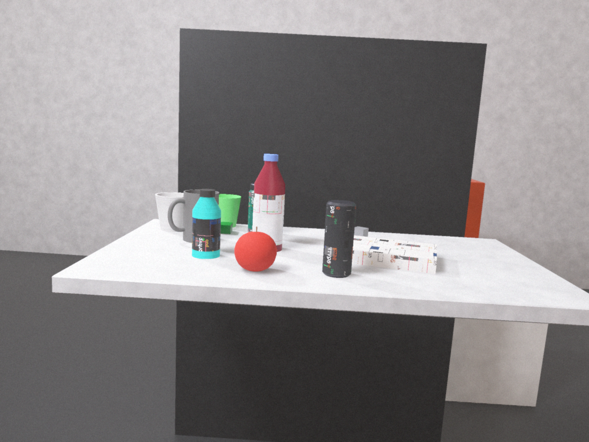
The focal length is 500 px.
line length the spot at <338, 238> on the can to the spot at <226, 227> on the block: 408 millimetres
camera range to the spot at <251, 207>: 1191 millimetres
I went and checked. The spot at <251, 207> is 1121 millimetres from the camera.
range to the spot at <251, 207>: 1121 millimetres
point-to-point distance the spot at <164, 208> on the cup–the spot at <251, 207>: 194 millimetres
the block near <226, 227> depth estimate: 1128 millimetres
